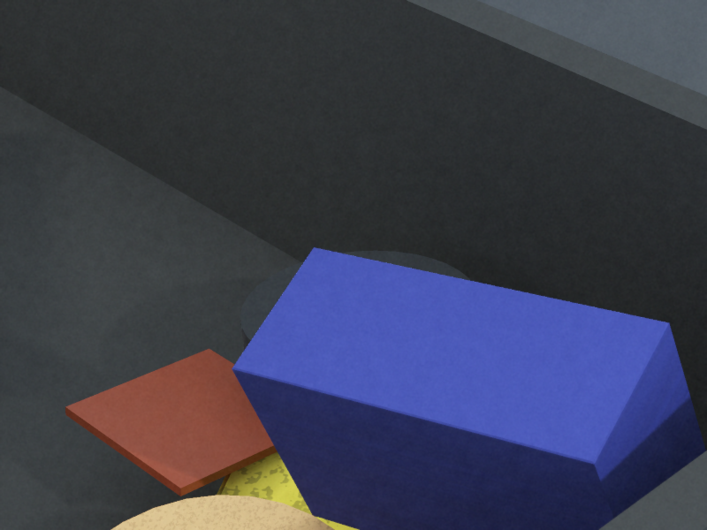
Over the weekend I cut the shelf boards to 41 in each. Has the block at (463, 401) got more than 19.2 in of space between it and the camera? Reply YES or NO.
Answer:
NO
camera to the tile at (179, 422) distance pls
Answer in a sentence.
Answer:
The distance between the lens and the tile at (179, 422) is 20.2 in.
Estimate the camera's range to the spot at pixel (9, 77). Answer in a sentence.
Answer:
The camera sees the spot at pixel (9, 77) at a depth of 29.3 in.
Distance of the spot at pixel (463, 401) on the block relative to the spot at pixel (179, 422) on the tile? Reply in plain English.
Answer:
Straight-line distance, the spot at pixel (179, 422) on the tile to the spot at pixel (463, 401) on the block: 5.3 in.
